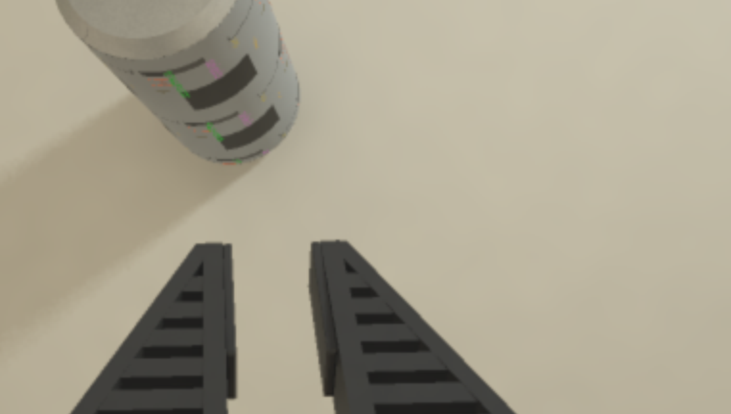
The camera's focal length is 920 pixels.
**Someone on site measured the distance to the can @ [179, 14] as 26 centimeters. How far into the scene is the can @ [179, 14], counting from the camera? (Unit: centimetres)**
26 centimeters

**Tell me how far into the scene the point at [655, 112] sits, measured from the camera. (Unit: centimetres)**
40.9 centimeters

